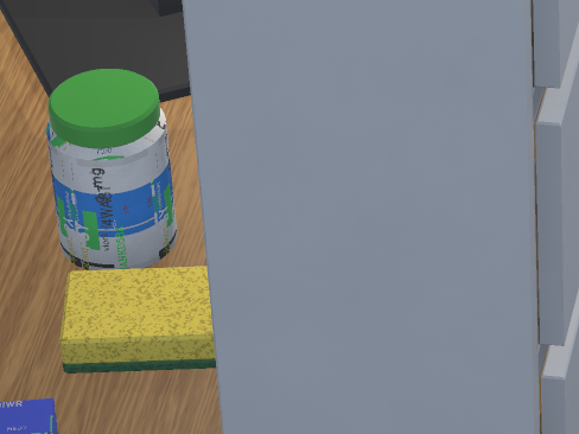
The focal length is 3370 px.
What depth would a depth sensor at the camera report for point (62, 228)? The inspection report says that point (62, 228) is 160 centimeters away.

160 centimeters

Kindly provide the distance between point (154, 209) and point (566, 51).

37 centimeters

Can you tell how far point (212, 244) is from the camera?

130 centimeters

